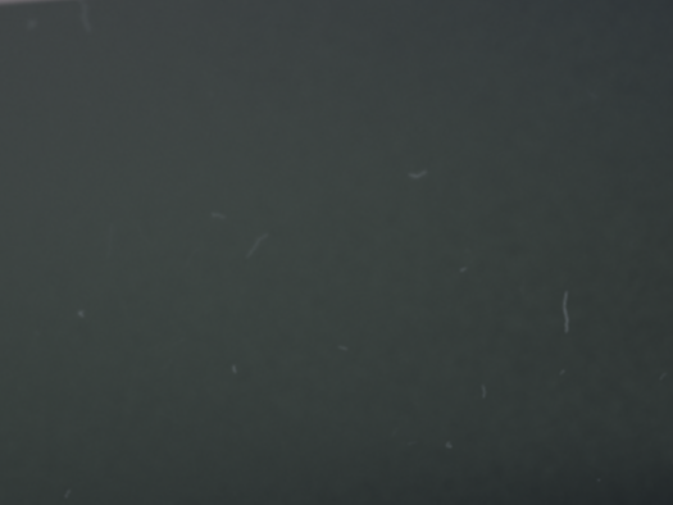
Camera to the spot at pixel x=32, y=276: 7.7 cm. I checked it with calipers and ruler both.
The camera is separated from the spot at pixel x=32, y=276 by 7.7 cm.
